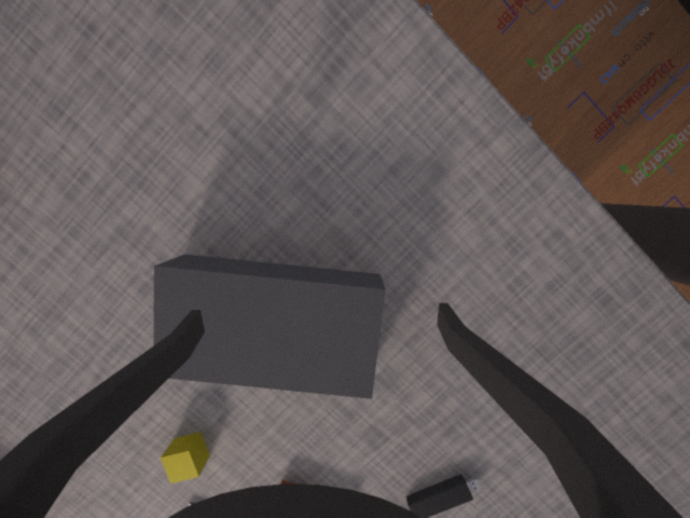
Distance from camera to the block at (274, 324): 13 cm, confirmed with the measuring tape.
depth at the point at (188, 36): 13.6 cm.
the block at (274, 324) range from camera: 13 cm.
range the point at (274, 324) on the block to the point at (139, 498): 11.8 cm.
